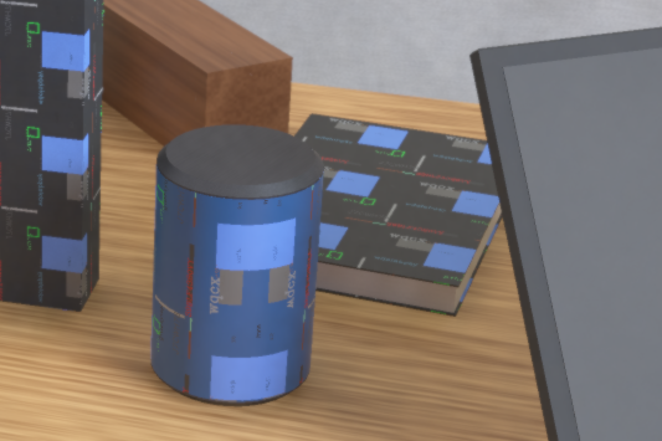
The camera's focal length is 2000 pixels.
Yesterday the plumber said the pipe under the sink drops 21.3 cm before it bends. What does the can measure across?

7.1 cm.

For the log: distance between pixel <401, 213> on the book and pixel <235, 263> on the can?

20.8 cm.

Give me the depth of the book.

104.7 cm.

